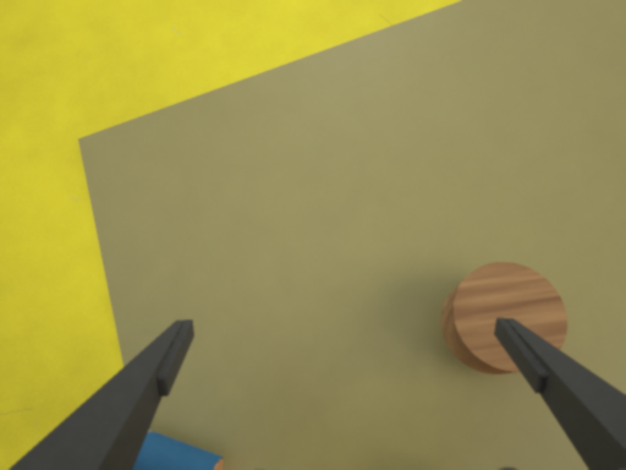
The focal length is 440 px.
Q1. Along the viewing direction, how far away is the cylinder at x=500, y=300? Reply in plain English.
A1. That's 152mm.

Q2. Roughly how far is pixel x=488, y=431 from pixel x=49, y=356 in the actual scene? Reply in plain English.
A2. Roughly 177mm.

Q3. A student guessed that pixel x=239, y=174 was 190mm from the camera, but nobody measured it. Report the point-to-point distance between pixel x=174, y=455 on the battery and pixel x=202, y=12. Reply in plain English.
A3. The distance is about 219mm.

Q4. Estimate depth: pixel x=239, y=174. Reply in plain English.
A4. Pixel x=239, y=174 sits about 205mm away.

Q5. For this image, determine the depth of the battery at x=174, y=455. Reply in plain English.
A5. The battery at x=174, y=455 sits about 154mm away.

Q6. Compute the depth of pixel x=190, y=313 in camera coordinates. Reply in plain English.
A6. Around 184mm.

